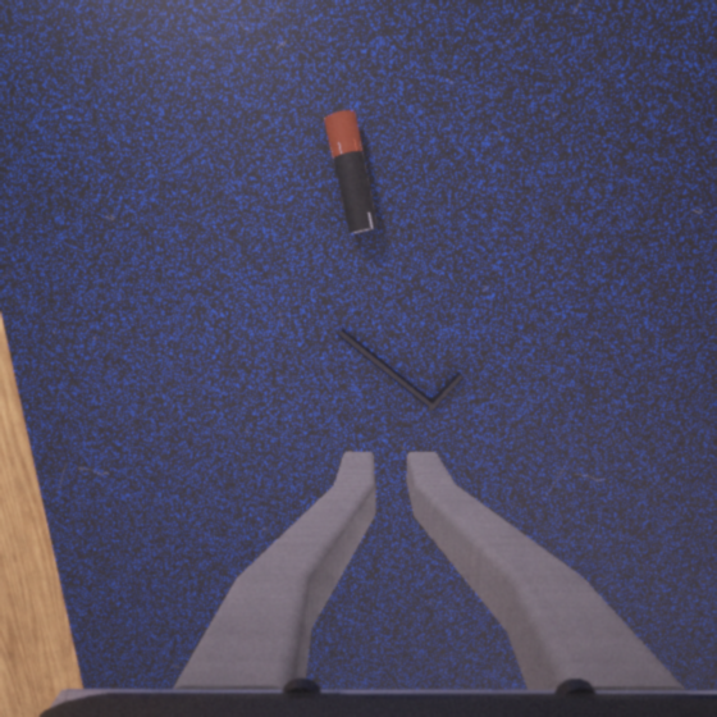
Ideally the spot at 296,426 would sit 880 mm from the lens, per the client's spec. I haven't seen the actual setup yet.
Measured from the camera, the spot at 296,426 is 312 mm away.
